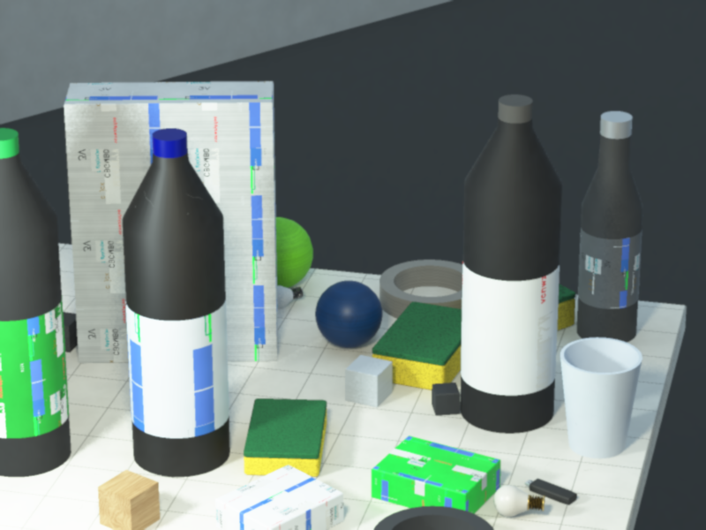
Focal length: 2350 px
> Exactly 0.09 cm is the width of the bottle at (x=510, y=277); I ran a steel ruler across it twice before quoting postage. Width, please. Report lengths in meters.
Roughly 0.09 m. The 0.09 cm figure must have the wrong number or unit.
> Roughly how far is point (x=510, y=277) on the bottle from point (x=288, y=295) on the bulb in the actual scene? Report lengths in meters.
~0.37 m
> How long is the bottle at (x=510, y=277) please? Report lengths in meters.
~0.32 m
